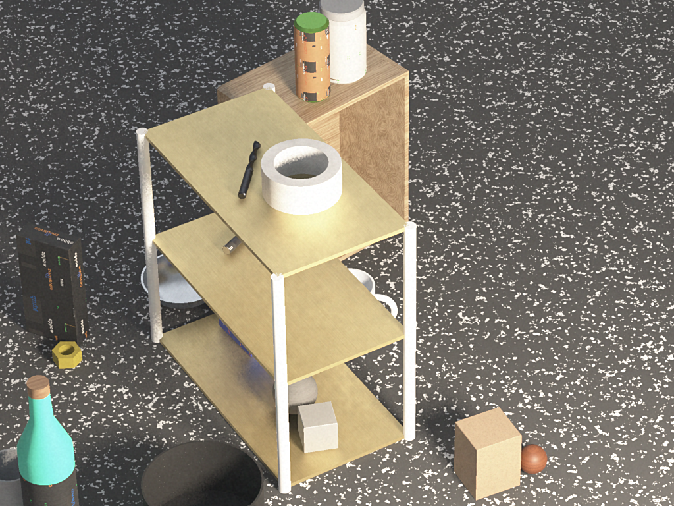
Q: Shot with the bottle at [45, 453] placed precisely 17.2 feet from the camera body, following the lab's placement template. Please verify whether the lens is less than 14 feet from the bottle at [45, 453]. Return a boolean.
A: False
